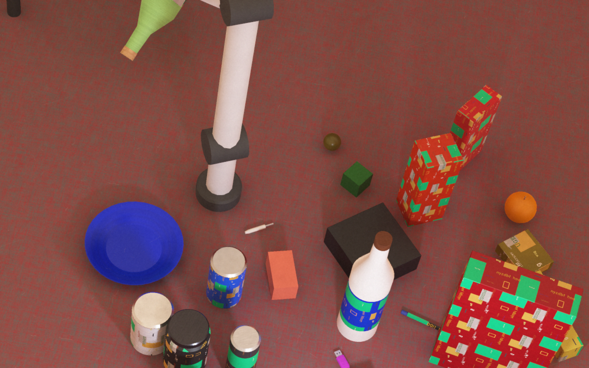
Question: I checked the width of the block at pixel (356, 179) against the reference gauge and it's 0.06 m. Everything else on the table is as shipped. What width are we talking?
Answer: 0.06 m

